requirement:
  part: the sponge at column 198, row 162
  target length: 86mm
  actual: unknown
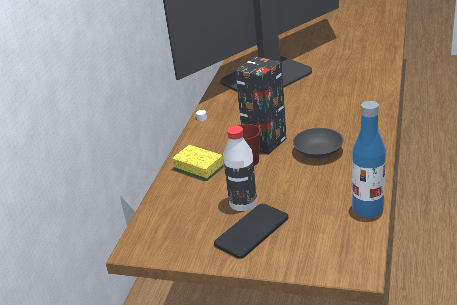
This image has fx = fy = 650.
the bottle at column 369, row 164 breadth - 58mm
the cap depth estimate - 1637mm
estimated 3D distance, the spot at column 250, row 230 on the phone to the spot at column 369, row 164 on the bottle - 255mm
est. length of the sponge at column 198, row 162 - 107mm
